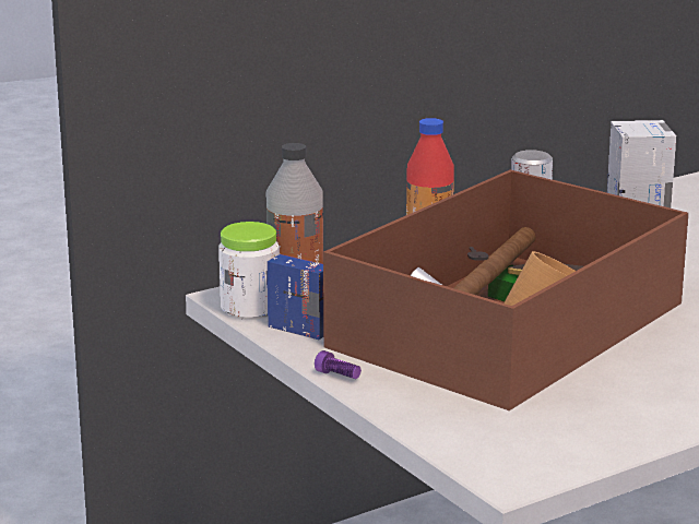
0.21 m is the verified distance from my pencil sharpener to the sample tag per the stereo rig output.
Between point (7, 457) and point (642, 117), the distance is 1.28 m.
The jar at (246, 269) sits 2 m from the camera.
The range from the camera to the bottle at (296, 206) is 2.04 m.
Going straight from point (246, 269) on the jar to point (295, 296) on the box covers 0.07 m.
